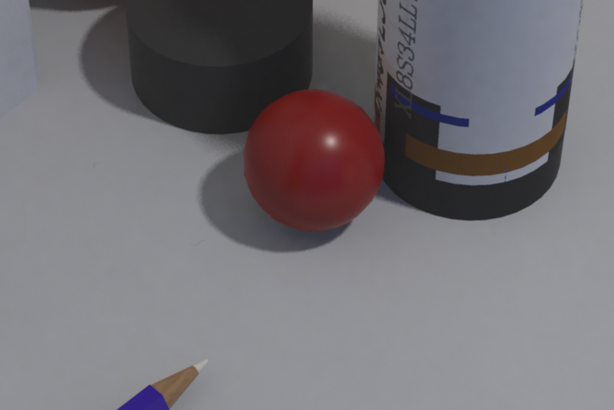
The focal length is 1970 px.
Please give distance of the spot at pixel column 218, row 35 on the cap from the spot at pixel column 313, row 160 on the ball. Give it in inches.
2.5
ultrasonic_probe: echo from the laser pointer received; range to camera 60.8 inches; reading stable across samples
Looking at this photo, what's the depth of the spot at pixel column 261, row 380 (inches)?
20.7
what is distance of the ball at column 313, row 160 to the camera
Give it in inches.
21
